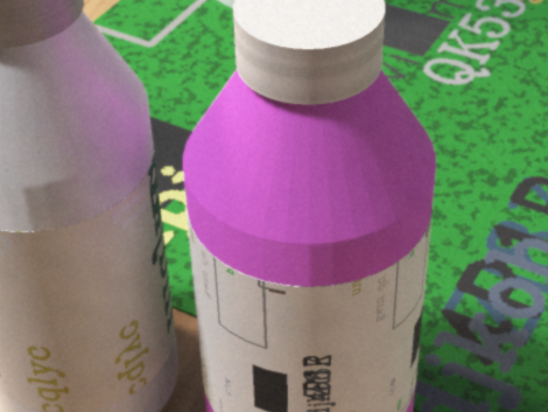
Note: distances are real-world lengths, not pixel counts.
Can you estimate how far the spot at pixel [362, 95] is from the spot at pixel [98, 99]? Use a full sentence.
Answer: Going straight from the spot at pixel [98, 99] to the spot at pixel [362, 95] covers 5.7 centimetres.
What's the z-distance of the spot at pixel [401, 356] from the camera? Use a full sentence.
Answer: The scene depth at the spot at pixel [401, 356] is 26.4 centimetres.
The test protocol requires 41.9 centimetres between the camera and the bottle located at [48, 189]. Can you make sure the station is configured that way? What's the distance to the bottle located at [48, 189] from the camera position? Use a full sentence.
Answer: Seen from the camera, the bottle located at [48, 189] lies at a depth of 23.7 centimetres.
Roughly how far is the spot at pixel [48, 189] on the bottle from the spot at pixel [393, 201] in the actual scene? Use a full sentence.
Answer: The distance from the spot at pixel [48, 189] on the bottle to the spot at pixel [393, 201] is 7.3 centimetres.
